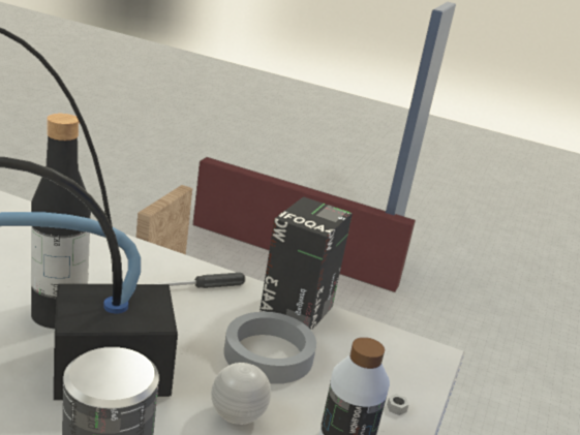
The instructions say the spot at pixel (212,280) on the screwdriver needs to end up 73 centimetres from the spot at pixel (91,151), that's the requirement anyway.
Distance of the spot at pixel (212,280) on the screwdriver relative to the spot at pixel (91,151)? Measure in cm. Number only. 30
